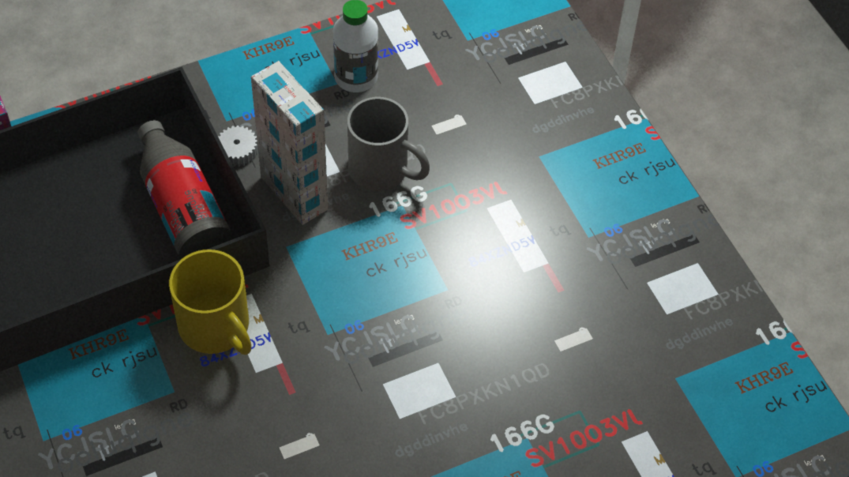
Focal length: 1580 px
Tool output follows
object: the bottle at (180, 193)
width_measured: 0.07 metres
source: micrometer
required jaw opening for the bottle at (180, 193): 0.07 metres
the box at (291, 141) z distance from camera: 1.9 metres
